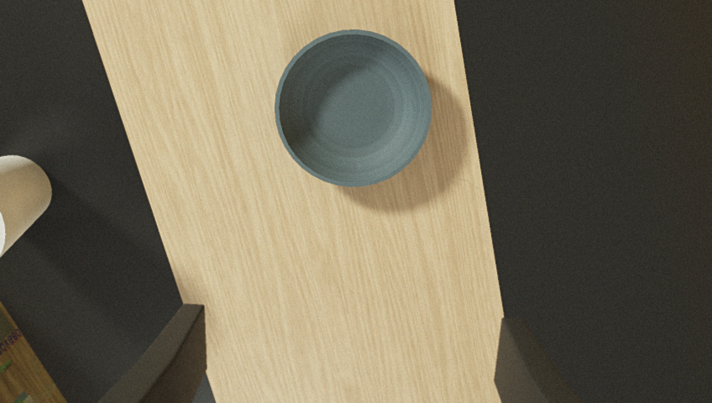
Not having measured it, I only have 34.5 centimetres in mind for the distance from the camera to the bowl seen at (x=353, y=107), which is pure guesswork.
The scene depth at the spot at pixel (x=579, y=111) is 42.5 centimetres.
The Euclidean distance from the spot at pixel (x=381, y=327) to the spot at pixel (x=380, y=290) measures 3.2 centimetres.
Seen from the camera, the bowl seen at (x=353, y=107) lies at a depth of 41.8 centimetres.
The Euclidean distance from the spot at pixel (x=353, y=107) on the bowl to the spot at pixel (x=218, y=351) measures 22.1 centimetres.
